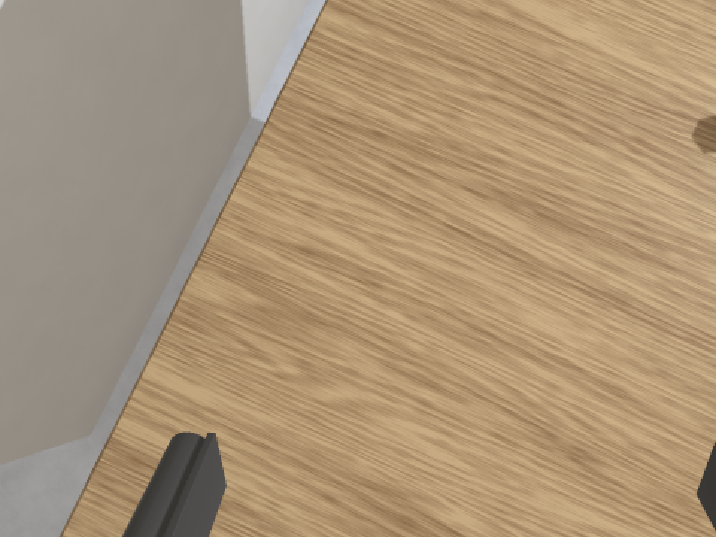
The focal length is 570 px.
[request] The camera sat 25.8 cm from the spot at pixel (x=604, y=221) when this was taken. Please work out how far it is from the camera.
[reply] 25.8 cm.
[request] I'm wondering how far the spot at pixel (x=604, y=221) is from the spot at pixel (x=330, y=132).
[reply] ~13.6 cm.
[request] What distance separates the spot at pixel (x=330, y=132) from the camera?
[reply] ~27.2 cm.
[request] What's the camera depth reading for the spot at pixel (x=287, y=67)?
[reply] ~109.1 cm.
